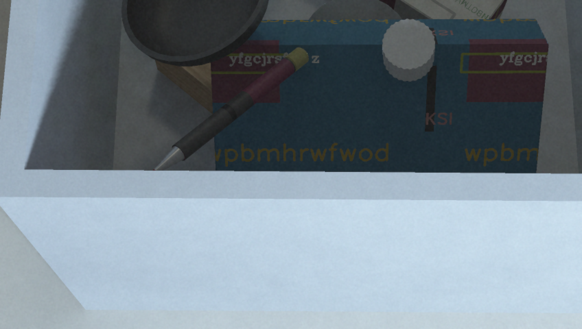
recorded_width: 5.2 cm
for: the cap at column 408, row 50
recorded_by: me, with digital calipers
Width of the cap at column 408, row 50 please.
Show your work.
Physical span ~ 5.2 cm, as given
No estimate is needed, so the answer is 5.2 cm.
